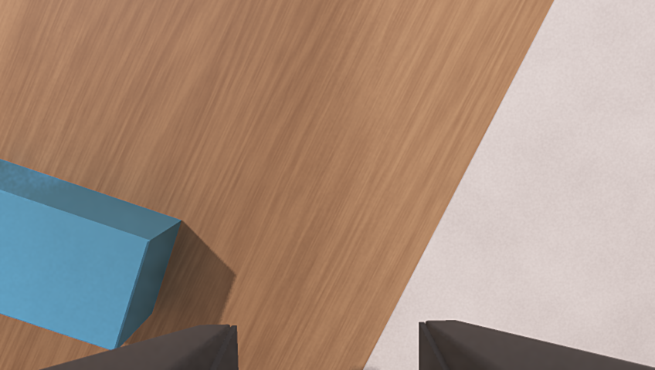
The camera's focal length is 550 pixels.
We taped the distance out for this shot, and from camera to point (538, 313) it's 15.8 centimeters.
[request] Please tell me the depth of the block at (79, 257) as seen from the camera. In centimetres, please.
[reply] Around 12.9 cm.
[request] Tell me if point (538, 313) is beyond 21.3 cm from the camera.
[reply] No.
